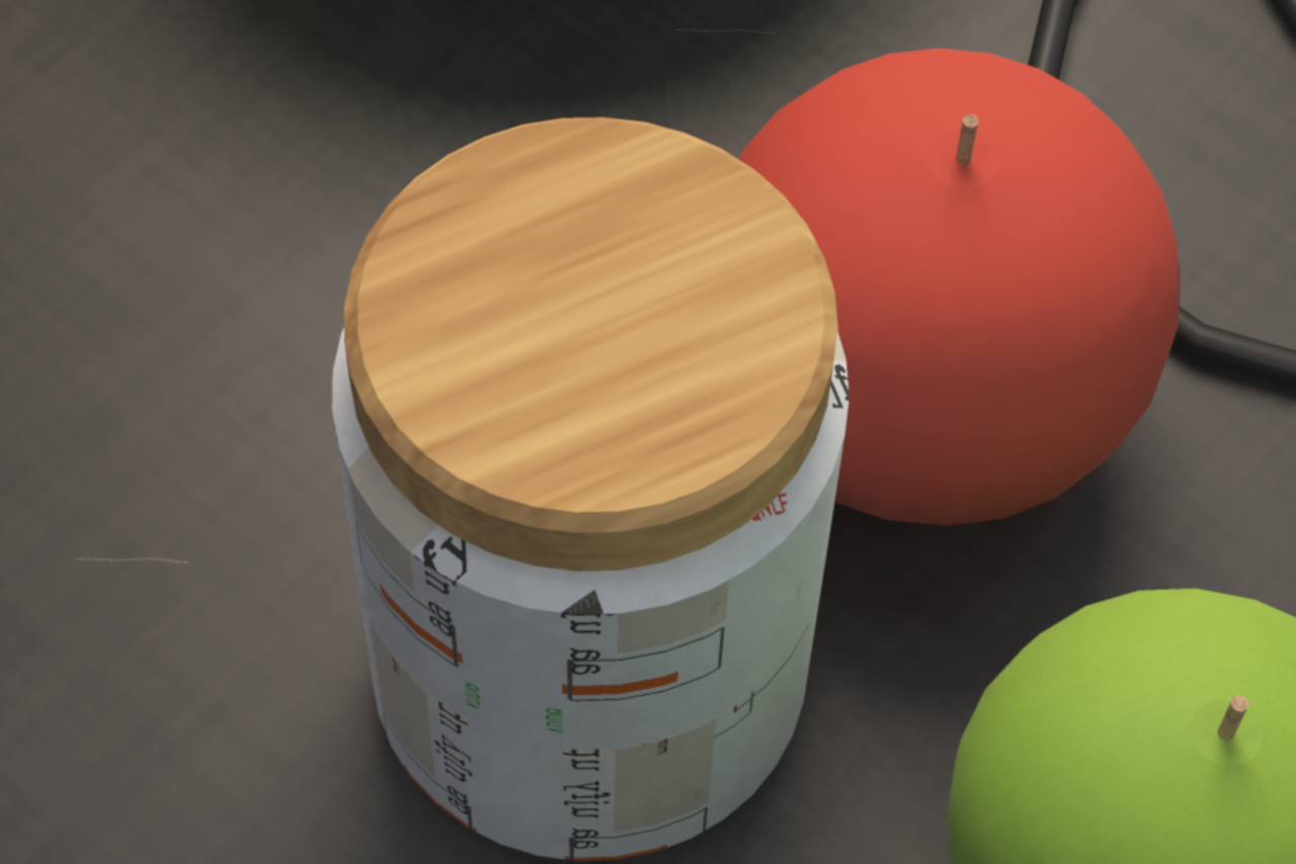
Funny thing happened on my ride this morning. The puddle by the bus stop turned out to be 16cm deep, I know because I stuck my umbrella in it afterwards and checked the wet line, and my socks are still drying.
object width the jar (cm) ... 7.2
